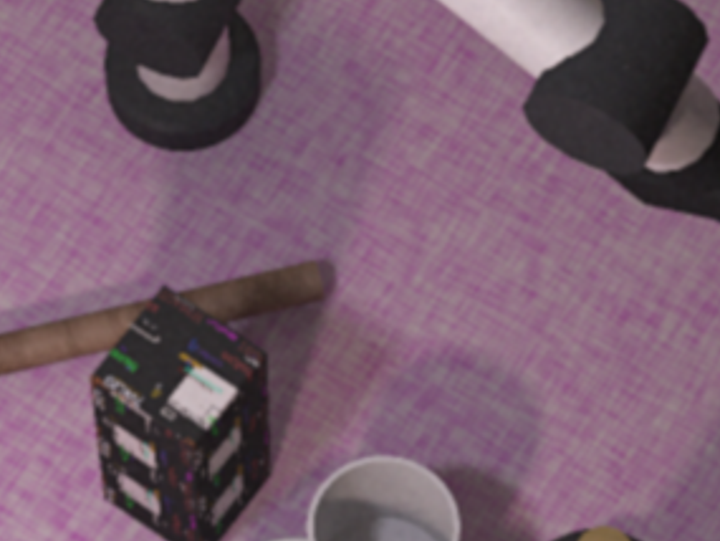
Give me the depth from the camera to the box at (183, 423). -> 2.87m
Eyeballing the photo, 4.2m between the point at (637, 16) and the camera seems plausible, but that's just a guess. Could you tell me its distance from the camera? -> 2.71m
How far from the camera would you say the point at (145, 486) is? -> 2.98m
